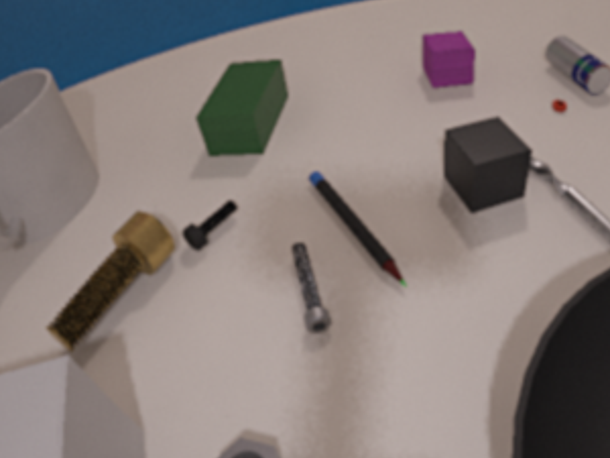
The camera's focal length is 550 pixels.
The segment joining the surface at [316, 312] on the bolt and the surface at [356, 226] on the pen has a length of 5.9cm.
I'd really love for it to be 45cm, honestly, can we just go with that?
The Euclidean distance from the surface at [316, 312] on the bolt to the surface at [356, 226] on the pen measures 5.9cm.
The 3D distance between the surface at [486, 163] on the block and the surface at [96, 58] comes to 232.5cm.
